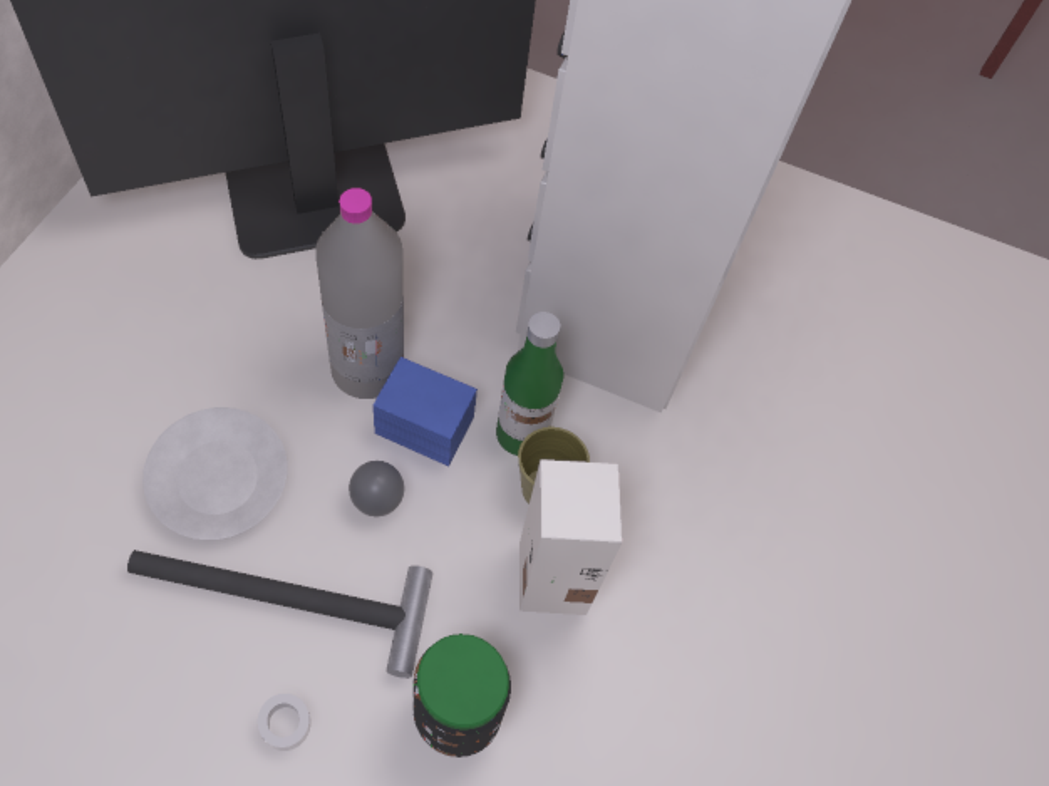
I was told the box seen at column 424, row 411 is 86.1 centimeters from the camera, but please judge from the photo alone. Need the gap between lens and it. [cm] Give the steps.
Actual span ≈ 10.3 cm
Edges: (381, 391), (467, 429)
Span in pixels = √((467 - 381)² + (429 - 391)²) = 94 px
Focal length ≈ 1030 px
Distance from the camera = focal length × actual span / span in pixels = 1030 × 10.3 / 94 = 112.9 cm
